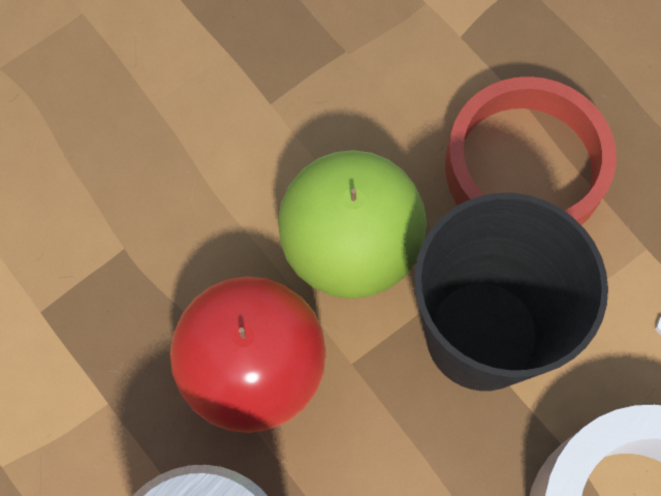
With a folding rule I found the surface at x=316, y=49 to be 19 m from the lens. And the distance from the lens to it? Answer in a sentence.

Roughly 0.618 m. The 19 m figure must have the wrong number or unit.

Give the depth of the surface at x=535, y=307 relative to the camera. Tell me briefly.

Maybe 0.55 m.

